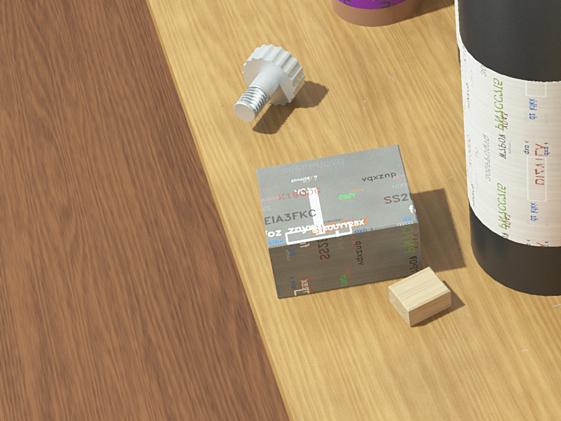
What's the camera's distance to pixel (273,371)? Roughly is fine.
About 85 centimeters.
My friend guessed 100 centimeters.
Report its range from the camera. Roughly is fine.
It's about 85 centimeters away.
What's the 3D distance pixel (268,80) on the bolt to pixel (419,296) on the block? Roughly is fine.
I get 20 centimeters.
